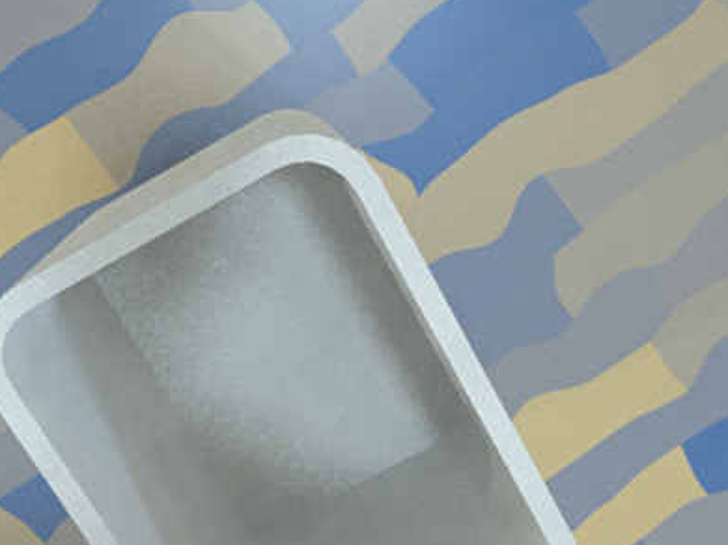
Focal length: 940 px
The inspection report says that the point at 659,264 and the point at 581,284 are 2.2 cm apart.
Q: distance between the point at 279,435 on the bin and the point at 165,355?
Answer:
3.9 cm
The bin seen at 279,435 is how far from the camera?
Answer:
26.1 cm.
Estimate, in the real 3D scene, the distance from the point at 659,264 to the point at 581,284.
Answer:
The stated value is 2.2 cm.
